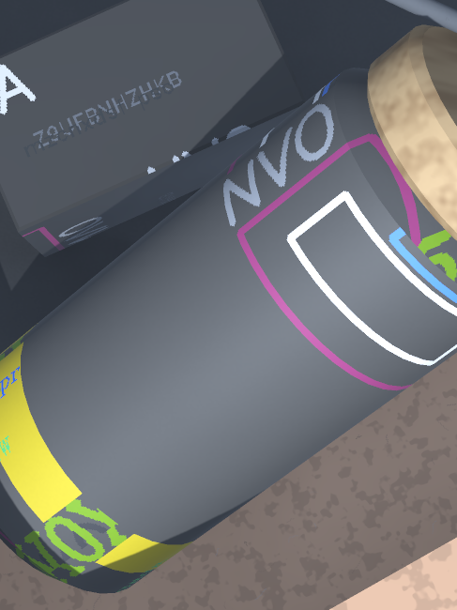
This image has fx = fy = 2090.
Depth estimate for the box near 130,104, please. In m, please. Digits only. 0.489
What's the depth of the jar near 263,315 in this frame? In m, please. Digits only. 0.425
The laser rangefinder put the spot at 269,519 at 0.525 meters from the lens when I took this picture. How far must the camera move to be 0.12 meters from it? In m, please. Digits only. 0.405
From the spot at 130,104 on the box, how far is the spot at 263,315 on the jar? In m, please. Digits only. 0.086
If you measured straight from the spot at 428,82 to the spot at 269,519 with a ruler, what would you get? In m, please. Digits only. 0.153
